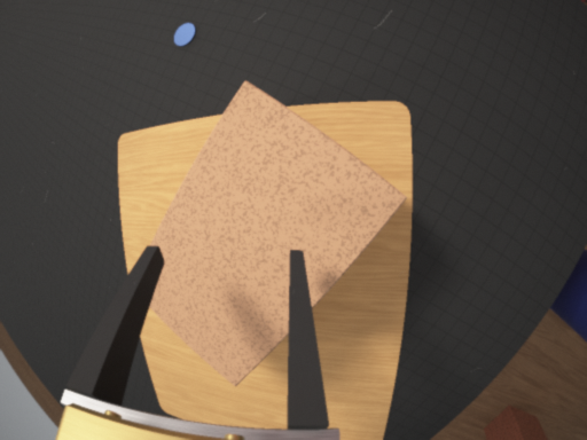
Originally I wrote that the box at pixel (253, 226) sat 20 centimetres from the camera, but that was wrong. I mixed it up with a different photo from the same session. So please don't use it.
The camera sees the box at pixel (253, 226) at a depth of 14.7 centimetres.
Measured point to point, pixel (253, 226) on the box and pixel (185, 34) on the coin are 18.3 centimetres apart.
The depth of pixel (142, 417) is 6.5 centimetres.
